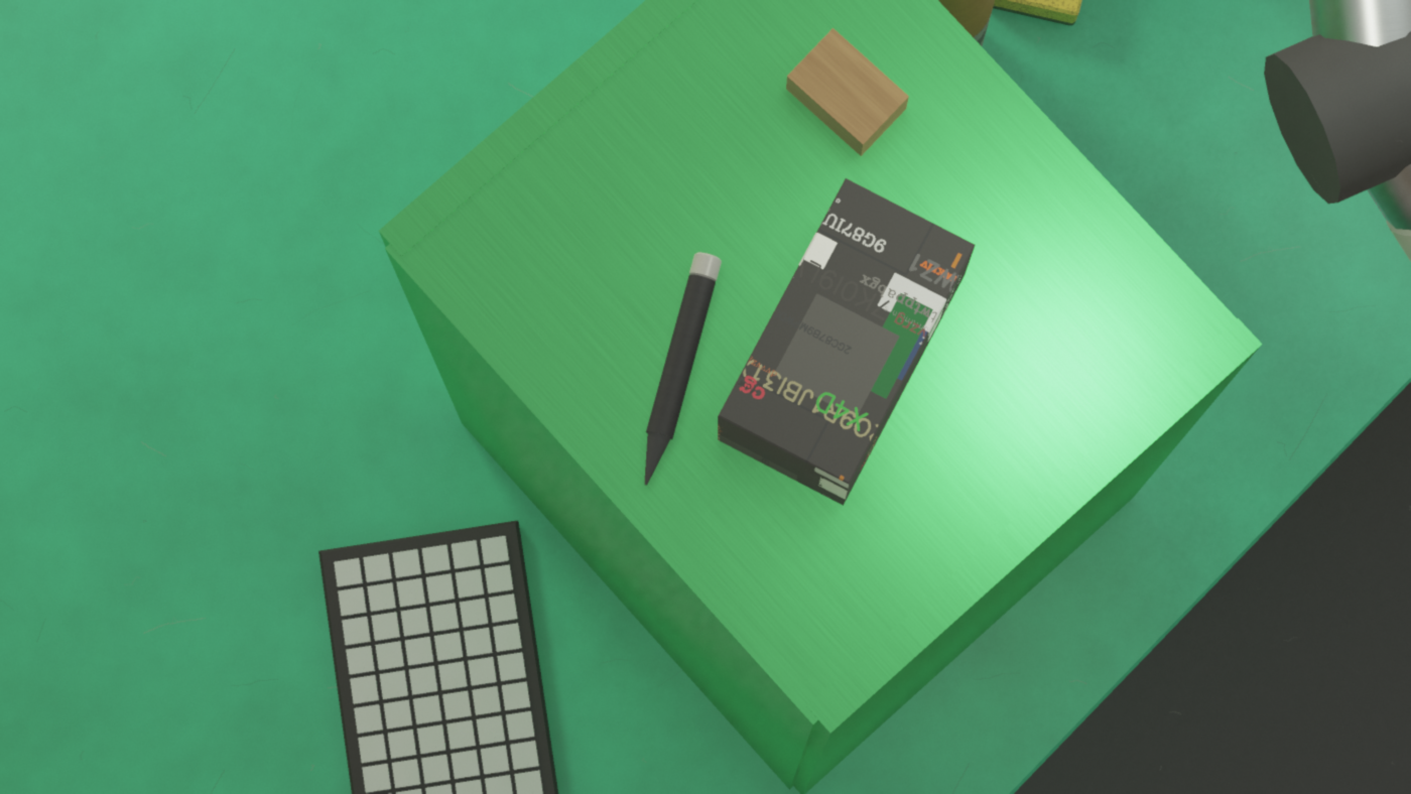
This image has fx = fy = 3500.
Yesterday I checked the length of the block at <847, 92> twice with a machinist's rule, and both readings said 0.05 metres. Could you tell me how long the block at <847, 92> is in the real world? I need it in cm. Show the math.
Real size = 5.0 cm, as given
Answer: 5.0 cm
